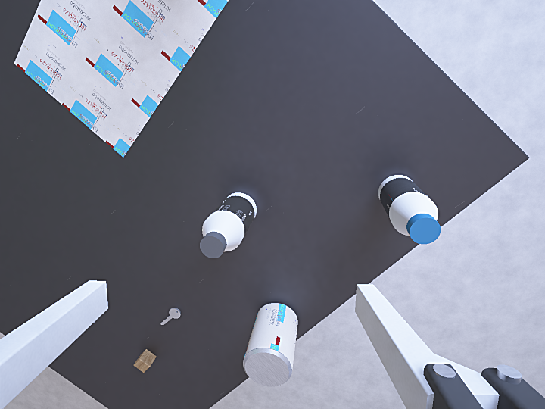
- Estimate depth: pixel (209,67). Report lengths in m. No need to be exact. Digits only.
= 0.42
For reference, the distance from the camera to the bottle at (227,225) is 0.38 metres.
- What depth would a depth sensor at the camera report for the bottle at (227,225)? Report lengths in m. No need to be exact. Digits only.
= 0.38
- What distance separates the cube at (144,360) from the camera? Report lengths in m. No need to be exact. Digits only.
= 0.6
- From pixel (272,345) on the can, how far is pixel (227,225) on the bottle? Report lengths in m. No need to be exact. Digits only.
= 0.19
